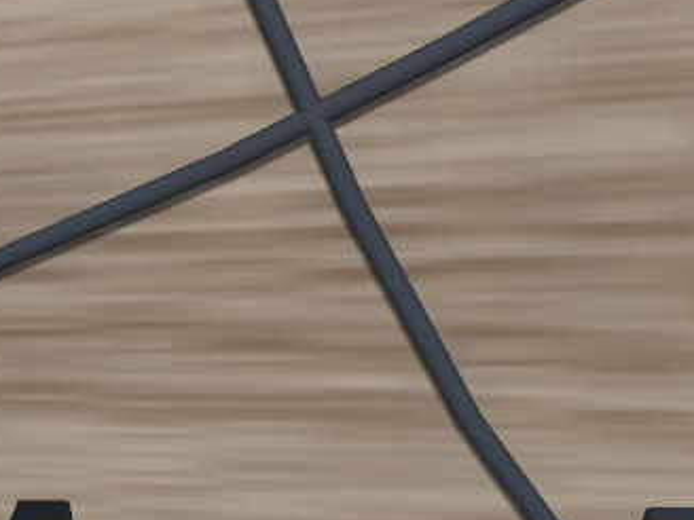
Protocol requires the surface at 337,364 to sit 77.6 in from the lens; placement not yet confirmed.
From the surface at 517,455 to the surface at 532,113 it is 2 in.
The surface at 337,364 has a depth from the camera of 5 in.
